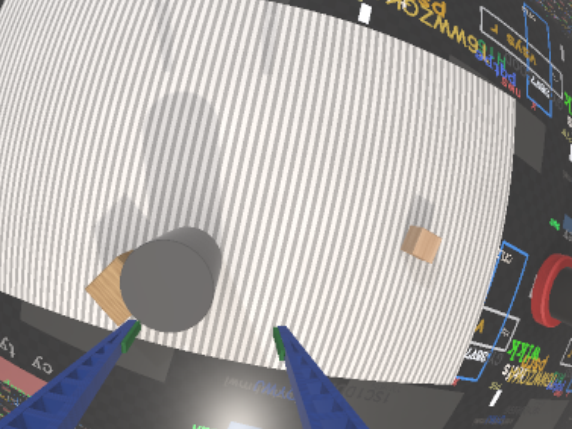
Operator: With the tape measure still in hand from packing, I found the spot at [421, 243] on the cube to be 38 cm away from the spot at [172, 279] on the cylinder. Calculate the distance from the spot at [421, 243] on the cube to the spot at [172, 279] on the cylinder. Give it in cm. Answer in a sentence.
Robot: The direct distance between the spot at [421, 243] on the cube and the spot at [172, 279] on the cylinder works out to 38 cm.
